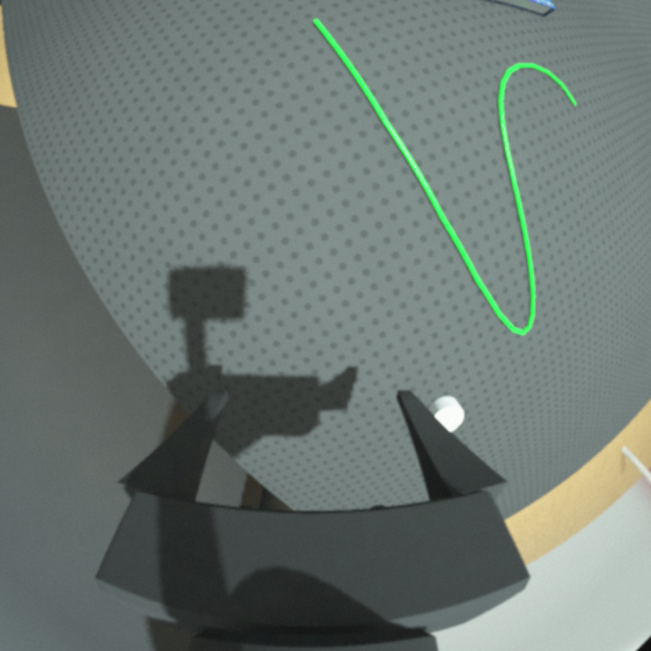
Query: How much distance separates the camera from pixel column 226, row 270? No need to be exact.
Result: Approximately 17cm.
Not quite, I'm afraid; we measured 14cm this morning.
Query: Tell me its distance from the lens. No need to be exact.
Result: 14cm from the camera.
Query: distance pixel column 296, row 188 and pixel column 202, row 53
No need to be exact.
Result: Straight line: 10cm.
